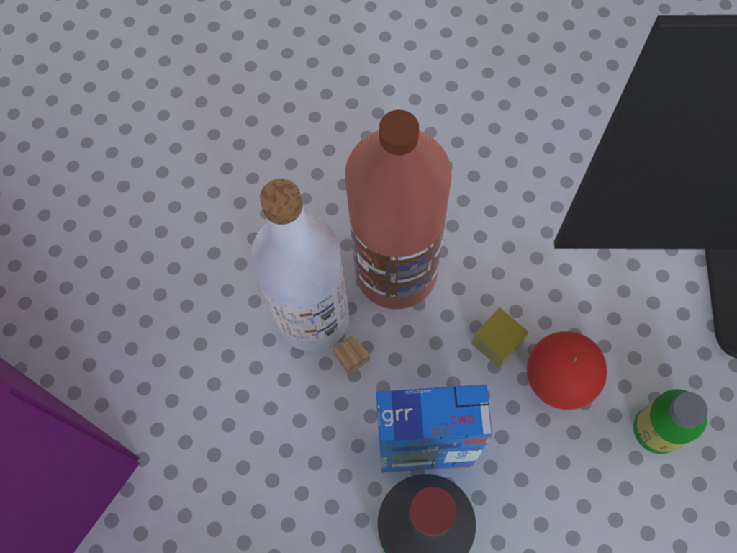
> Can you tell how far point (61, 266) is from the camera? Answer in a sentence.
It's about 97.5 centimeters away.
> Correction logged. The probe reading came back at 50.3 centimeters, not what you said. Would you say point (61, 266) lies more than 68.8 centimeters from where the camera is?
No.
